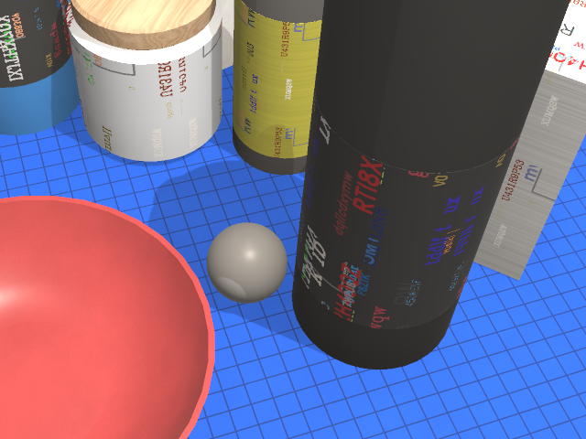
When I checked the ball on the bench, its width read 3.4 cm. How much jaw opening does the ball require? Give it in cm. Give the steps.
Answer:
Physical size: about 3.4 cm (given)
Answer: 3.4 cm
